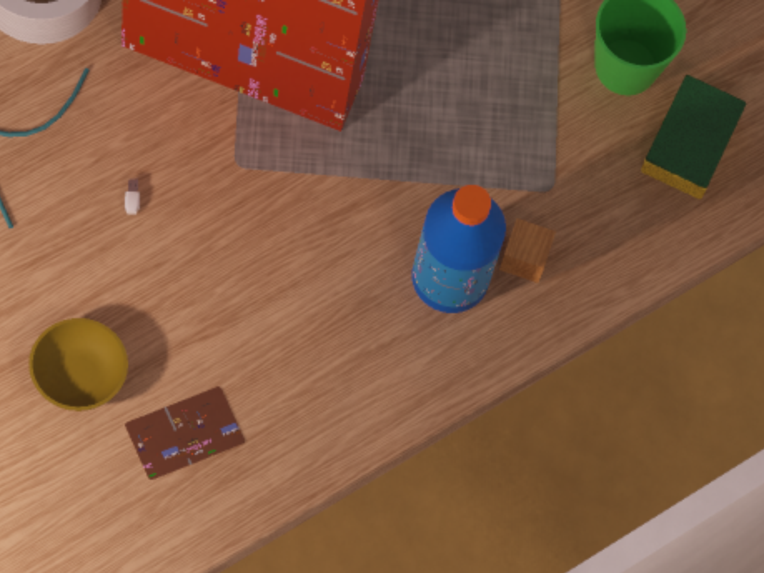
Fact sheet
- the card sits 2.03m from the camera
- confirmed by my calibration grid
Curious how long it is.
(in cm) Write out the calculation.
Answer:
Distance = 203.0 cm (your figure)
Endpoints: (137, 451), (231, 414)
Size in the image = sqrt((231 - 137)^2 + (451 - 414)^2) = 101 px
Focal length ≈ 3160 px
Physical size = distance * size in the image / focal length = 203.0 * 101 / 3160 = 6.5 cm
